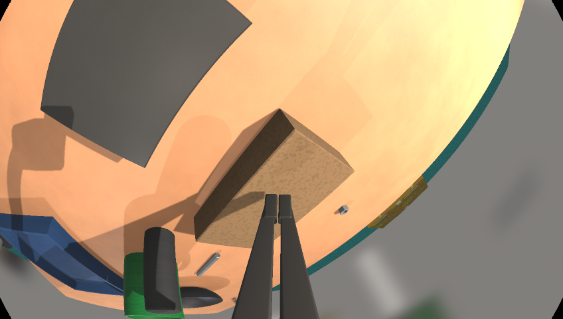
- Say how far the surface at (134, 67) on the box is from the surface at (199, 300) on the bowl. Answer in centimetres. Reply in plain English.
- That's roughly 47.1 centimeters.
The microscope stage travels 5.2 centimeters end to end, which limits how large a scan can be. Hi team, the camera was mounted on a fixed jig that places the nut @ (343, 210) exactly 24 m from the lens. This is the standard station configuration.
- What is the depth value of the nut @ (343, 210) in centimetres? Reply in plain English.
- About 23.8 centimeters, going by the photo. Is 24 m a typo?
